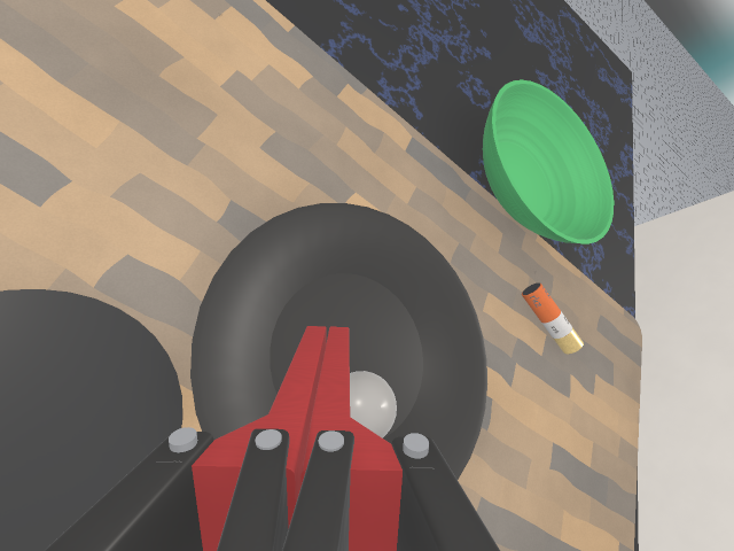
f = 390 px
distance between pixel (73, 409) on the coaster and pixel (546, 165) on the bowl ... 327 millimeters
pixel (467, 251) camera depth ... 246 millimeters
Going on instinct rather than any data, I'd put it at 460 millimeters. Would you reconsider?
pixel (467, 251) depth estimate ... 246 millimeters
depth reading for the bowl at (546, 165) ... 307 millimeters
